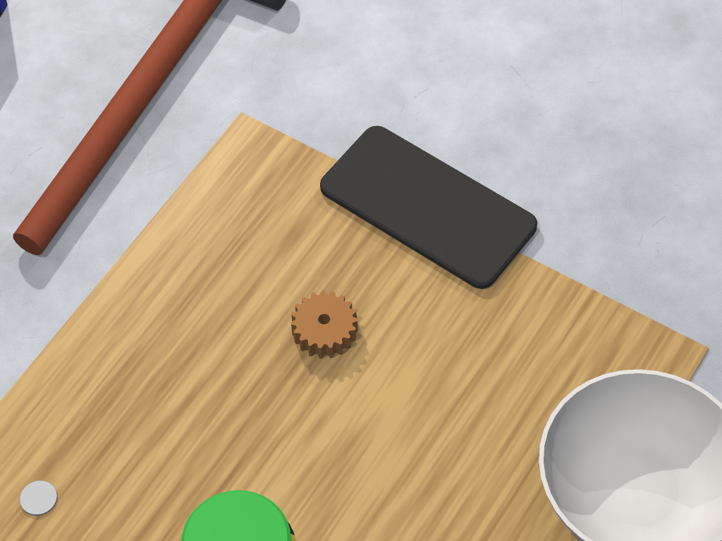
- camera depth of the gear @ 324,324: 1.169 m
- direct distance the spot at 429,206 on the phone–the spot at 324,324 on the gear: 0.13 m
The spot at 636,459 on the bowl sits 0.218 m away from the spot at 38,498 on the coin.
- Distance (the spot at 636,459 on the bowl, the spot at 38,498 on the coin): 0.218 m
